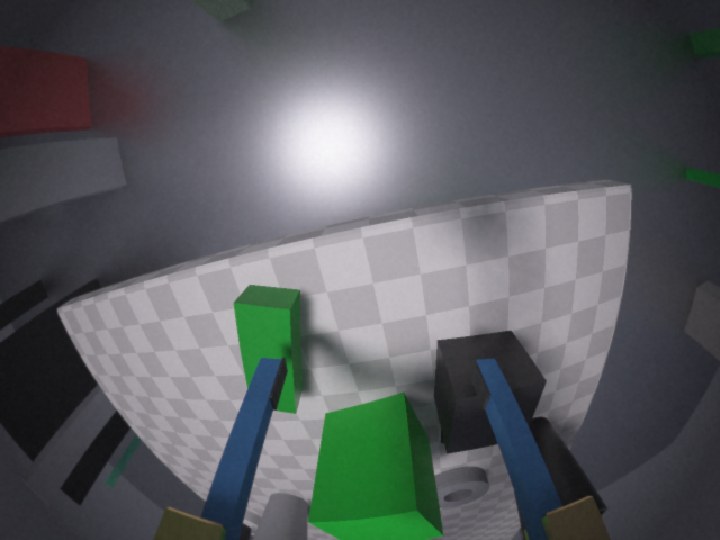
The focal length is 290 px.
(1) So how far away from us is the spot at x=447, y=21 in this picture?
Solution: 79 centimetres
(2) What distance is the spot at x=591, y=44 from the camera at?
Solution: 73 centimetres
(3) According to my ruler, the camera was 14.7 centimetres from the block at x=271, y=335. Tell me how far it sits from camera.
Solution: 14.7 centimetres
